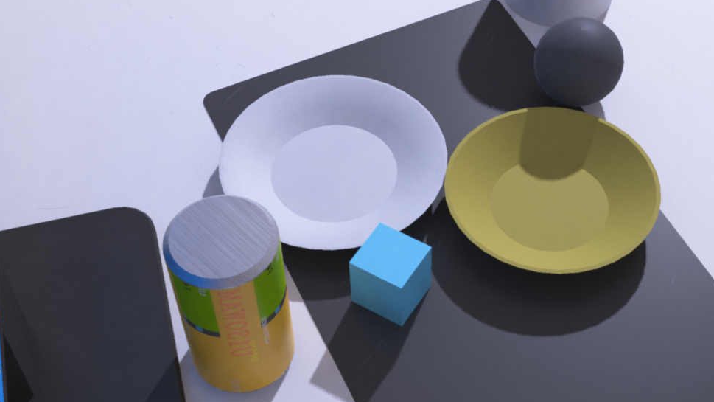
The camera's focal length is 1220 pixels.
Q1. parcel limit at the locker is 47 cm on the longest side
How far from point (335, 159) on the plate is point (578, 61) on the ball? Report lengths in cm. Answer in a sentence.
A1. That's roughly 18.3 cm.

